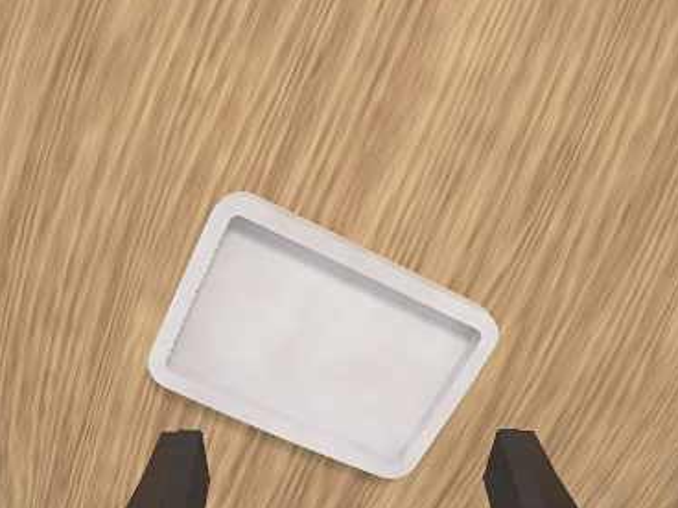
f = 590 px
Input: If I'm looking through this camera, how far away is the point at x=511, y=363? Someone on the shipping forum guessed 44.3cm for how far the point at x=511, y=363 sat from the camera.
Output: 26.6cm
